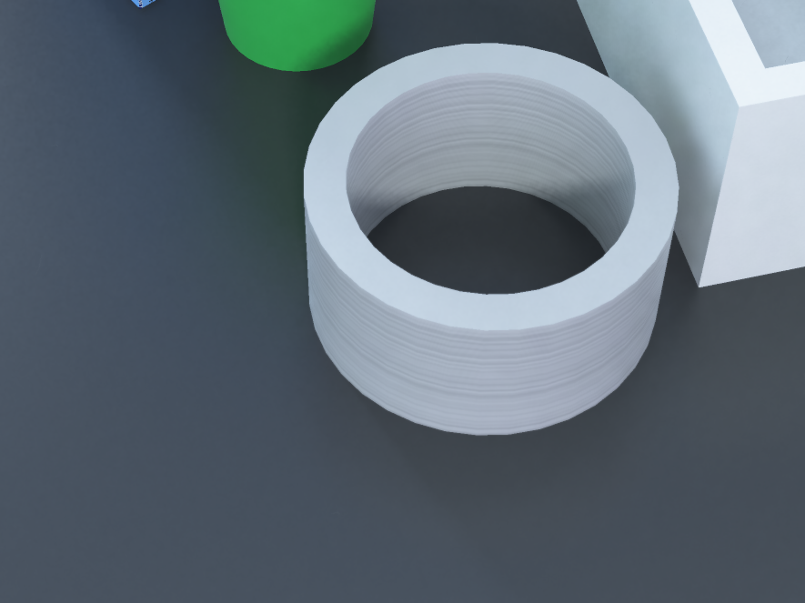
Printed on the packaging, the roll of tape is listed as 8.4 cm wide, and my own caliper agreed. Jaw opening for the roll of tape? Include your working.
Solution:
Real span: about 8.4 cm (as stated)
Answer: 8.4 cm
